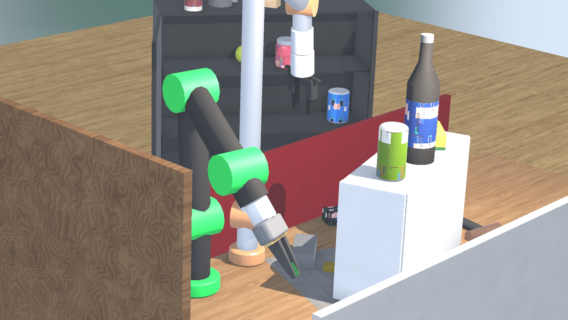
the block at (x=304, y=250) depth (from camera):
10.3 feet.
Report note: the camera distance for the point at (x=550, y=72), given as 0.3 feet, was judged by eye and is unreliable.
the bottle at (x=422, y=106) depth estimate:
9.8 feet.
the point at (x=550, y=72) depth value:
24.8 feet.
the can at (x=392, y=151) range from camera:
9.5 feet.
